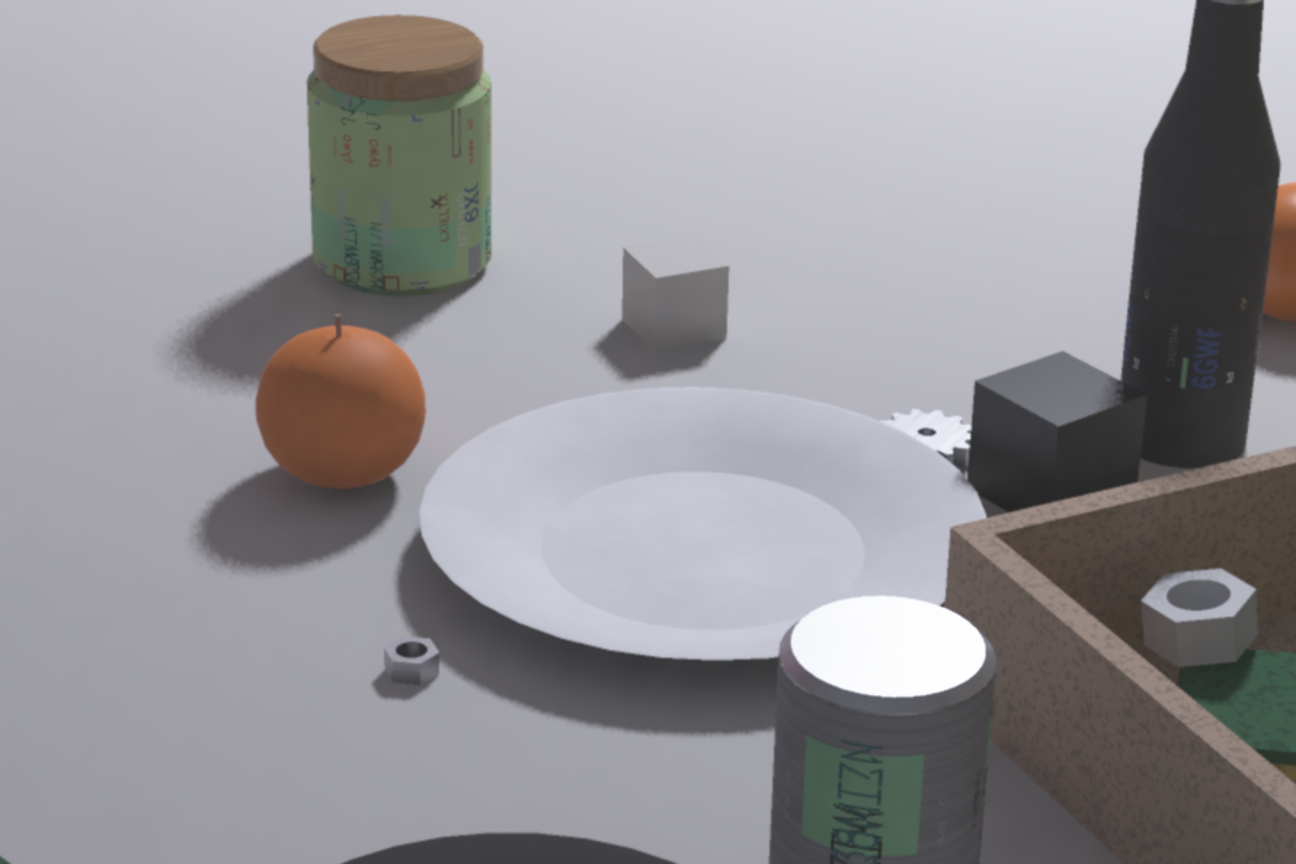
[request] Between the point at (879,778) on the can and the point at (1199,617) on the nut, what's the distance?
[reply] 210 mm
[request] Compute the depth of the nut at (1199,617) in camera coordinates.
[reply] 1234 mm
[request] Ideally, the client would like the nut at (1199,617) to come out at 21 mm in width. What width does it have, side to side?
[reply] 43 mm
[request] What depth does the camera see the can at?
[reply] 1076 mm
